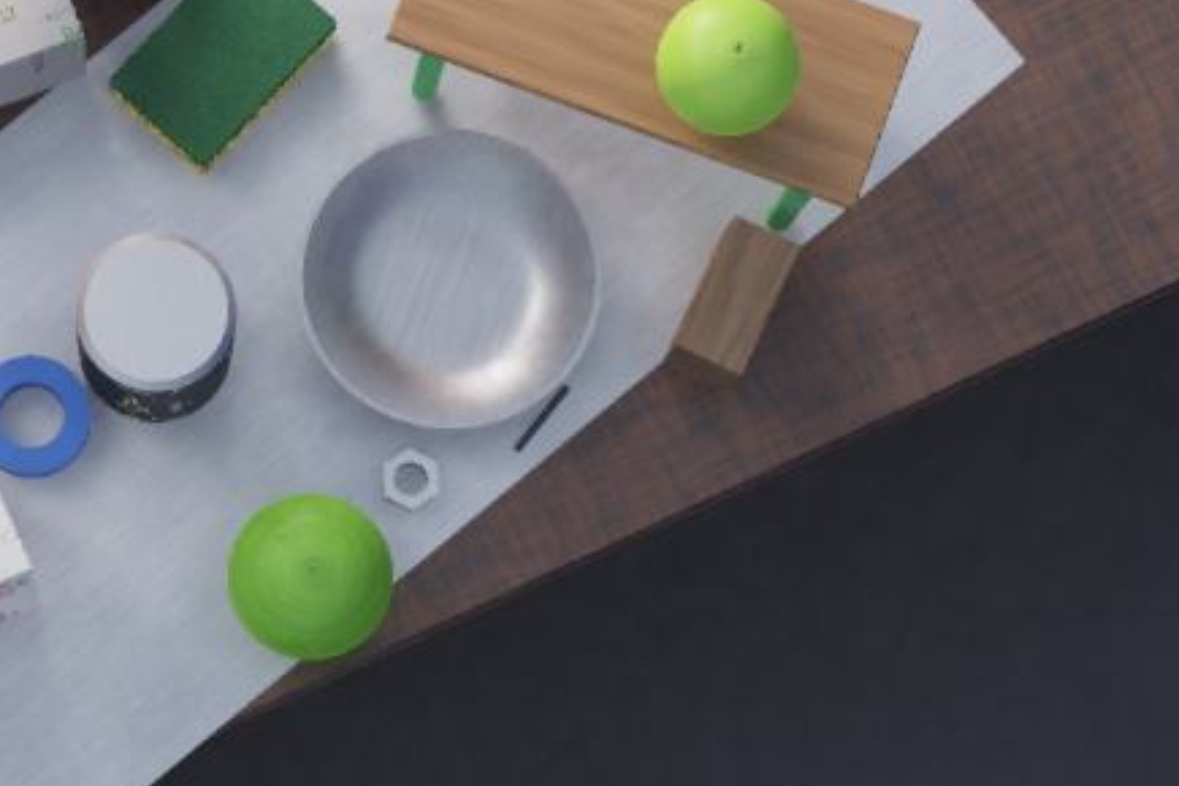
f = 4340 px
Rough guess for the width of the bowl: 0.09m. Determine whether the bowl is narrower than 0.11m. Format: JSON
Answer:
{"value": false}
